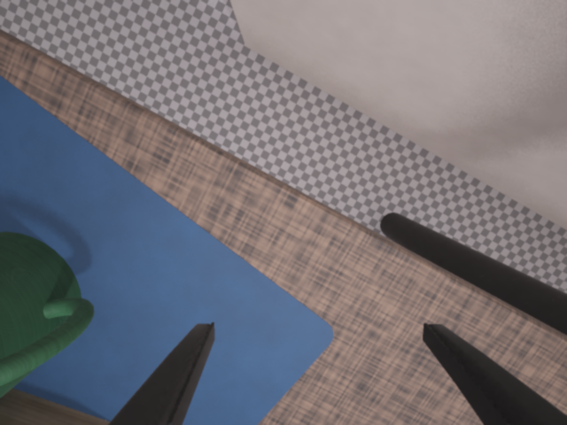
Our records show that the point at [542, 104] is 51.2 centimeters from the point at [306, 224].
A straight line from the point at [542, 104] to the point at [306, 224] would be 51.2 centimeters long.
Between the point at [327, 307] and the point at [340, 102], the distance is 98.1 centimeters.
